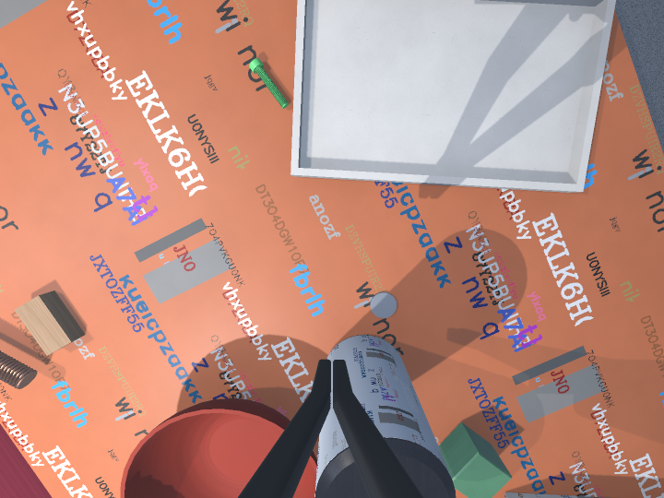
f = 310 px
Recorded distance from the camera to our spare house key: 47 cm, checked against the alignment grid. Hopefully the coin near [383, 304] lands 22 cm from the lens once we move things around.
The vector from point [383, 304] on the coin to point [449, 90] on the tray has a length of 17 cm.
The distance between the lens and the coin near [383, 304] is 25 cm.
